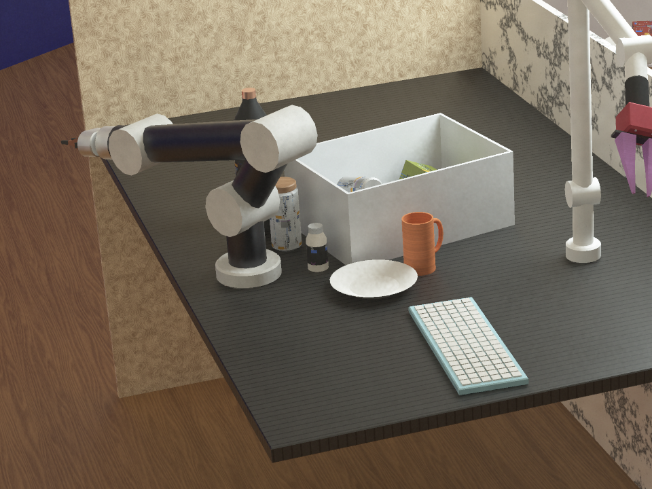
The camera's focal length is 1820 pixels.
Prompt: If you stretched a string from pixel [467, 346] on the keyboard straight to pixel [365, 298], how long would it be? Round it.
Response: 1 ft

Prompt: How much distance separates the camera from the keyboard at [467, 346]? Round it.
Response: 11 ft

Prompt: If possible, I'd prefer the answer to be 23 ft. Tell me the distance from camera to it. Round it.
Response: 11 ft

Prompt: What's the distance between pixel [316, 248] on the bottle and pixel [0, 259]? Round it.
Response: 8 ft

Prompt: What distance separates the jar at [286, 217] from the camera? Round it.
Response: 13 ft

